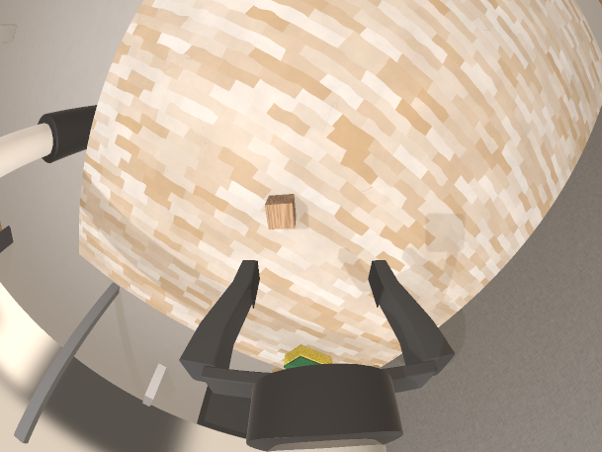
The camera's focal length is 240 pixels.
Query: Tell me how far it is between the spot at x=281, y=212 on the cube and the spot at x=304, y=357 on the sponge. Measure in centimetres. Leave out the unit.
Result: 29.6
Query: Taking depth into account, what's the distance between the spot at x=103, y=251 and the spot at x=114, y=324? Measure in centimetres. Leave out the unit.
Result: 185.4
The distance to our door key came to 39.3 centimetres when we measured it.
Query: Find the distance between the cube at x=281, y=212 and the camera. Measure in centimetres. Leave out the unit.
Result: 26.2
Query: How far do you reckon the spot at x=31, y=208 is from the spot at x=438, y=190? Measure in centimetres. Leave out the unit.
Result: 237.5
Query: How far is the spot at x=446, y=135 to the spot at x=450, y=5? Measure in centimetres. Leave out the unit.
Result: 17.8
